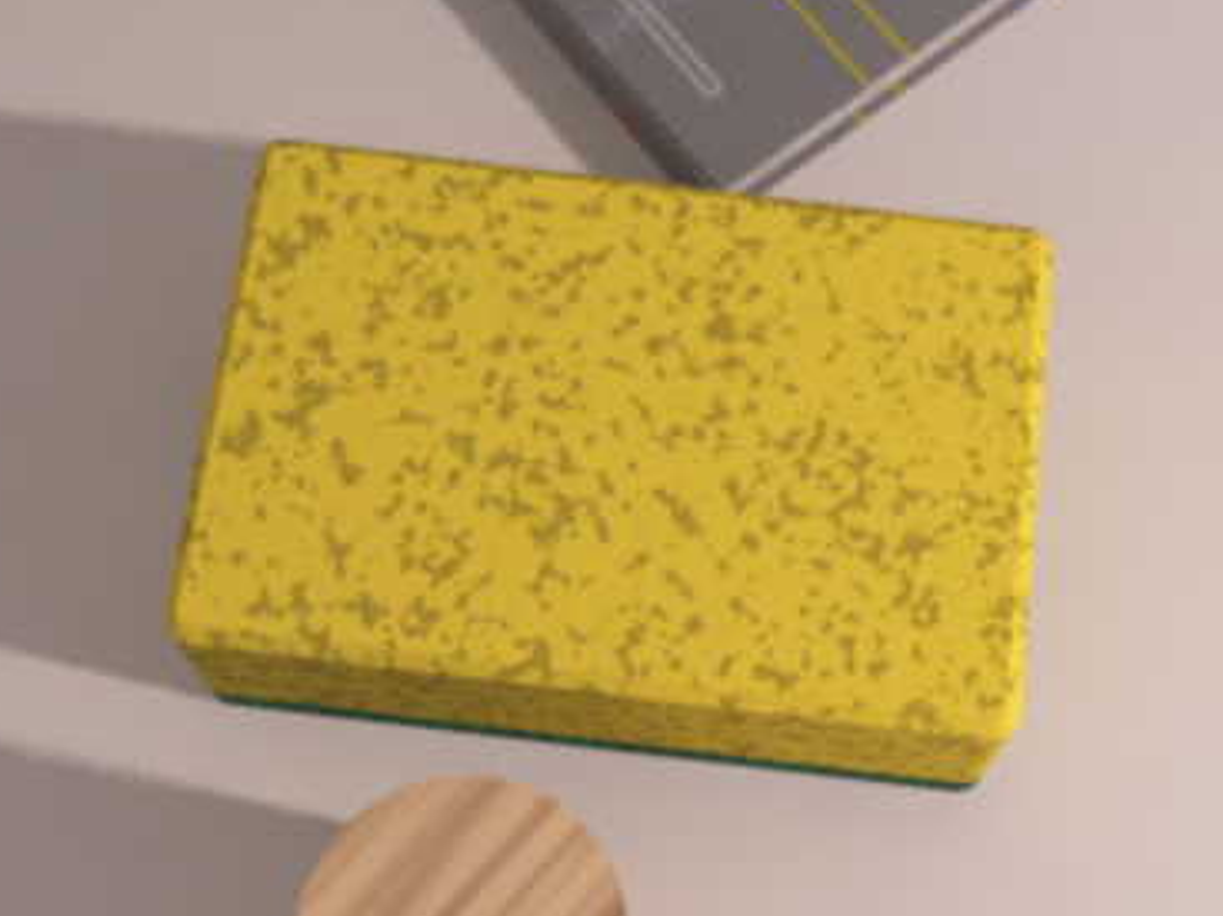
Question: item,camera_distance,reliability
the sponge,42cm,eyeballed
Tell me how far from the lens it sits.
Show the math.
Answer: Physical span ≈ 7.5 cm
Edges: (582, 743), (649, 184)
Span in pixels = sqrt((649 - 582)^2 + (743 - 184)^2) = 563 px
Focal length ≈ 2370 px
Distance from the camera = focal length * physical span / span in pixels = 2370 * 7.5 / 563 = 31.6 cm
